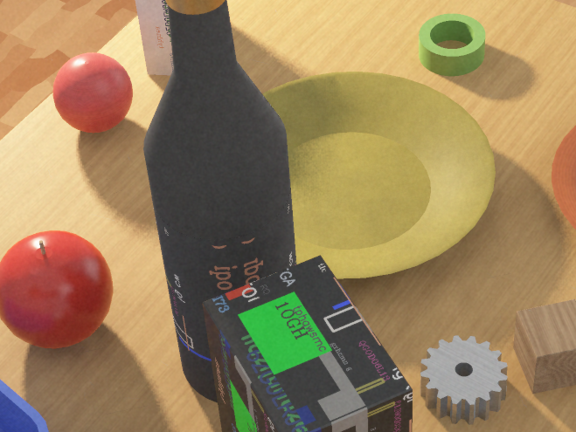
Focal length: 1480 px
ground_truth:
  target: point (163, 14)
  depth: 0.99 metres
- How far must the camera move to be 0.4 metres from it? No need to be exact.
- That comes to 0.59 metres.
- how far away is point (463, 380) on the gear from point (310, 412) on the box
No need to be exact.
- 0.2 metres
